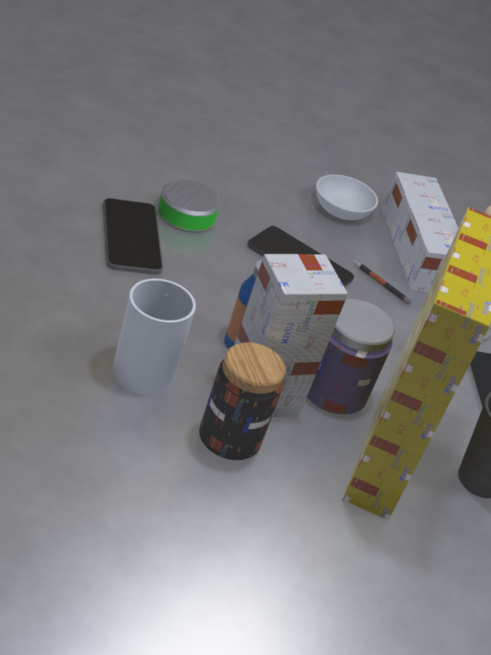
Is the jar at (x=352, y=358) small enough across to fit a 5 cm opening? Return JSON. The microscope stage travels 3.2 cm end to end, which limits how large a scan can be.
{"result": false}
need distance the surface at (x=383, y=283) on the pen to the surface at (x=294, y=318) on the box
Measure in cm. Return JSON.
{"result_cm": 39.2}
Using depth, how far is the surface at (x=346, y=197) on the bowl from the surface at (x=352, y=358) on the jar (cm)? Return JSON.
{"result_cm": 50.1}
